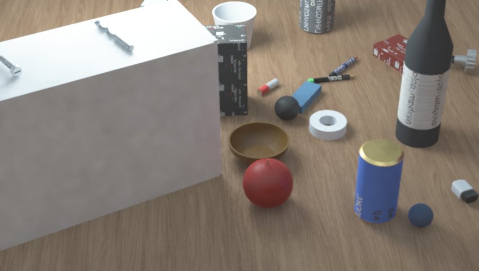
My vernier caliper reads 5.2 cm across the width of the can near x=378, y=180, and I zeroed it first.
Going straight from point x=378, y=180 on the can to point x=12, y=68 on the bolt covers 45 cm.
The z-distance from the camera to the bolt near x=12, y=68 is 91.9 cm.
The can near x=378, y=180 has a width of 5.2 cm.
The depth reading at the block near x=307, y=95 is 123.9 cm.
